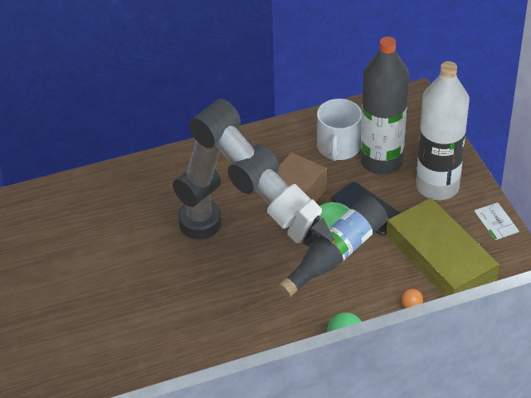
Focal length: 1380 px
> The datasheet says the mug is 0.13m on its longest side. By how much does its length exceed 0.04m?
That would be 0.09m.
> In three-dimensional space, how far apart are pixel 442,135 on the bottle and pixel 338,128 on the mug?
The direct distance between pixel 442,135 on the bottle and pixel 338,128 on the mug works out to 0.25m.
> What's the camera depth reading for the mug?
The distance between the lens and the mug is 2.87m.
